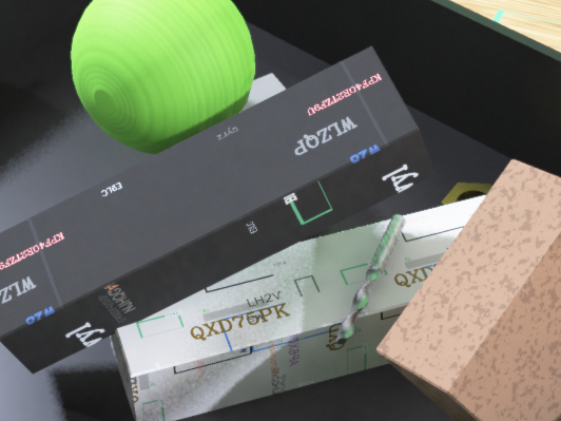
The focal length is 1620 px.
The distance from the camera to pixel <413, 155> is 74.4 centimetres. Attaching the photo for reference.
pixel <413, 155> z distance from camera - 74.4 centimetres
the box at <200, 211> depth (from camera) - 73.7 centimetres
